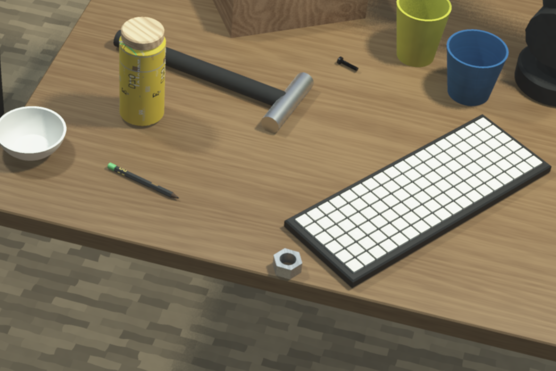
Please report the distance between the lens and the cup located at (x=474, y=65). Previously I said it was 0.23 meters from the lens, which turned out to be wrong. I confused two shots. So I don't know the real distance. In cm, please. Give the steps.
Actual size ≈ 7.6 cm
Edges: (447, 67), (502, 67)
Size in the image = 502 - 447 = 55 px
Focal length ≈ 1450 px
Distance = focal length * actual size / size in the image = 1450 * 7.6 / 55 = 200.4 cm
